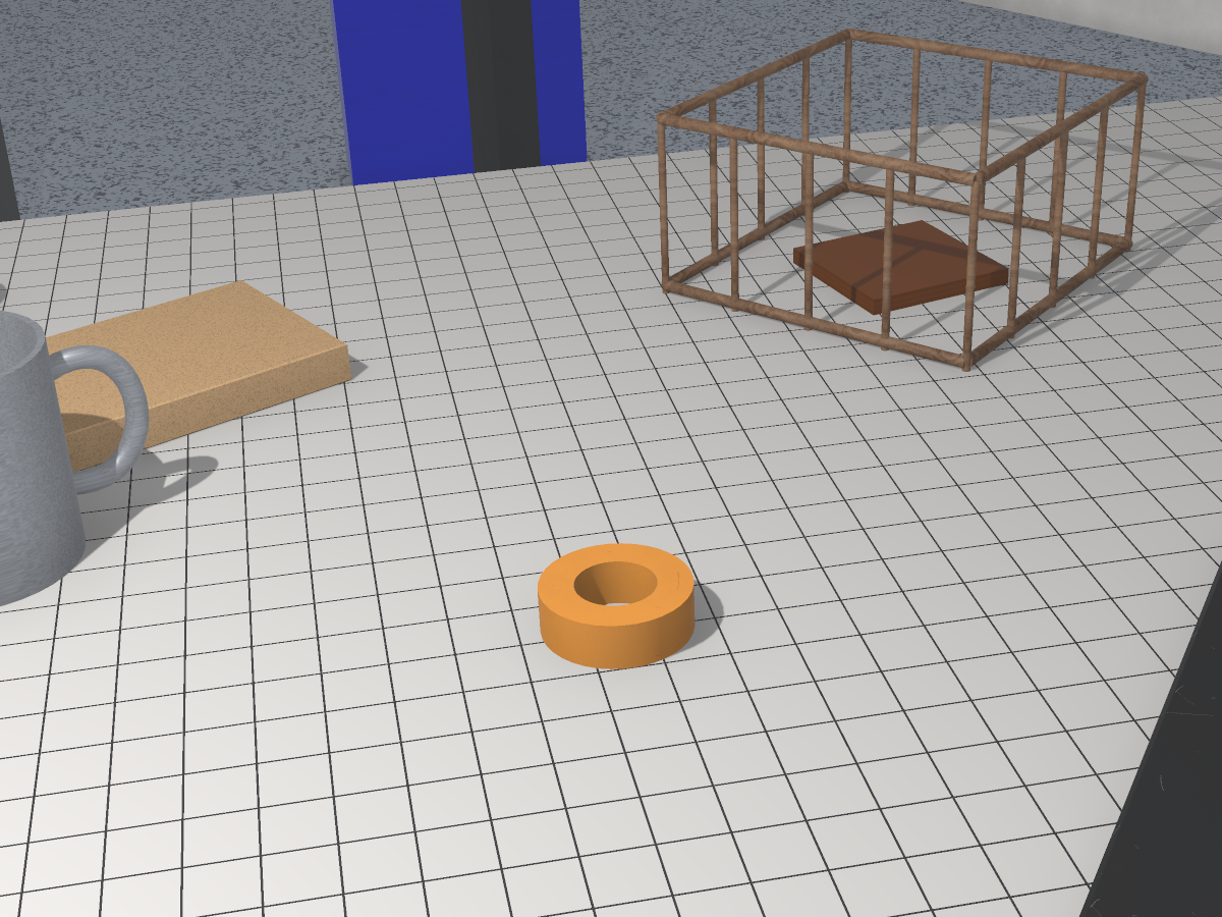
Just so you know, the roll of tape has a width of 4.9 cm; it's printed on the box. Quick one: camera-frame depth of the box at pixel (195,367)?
76.4 cm.

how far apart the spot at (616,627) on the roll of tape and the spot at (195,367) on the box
26.4 cm.

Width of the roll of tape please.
4.9 cm.

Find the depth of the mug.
63.4 cm.

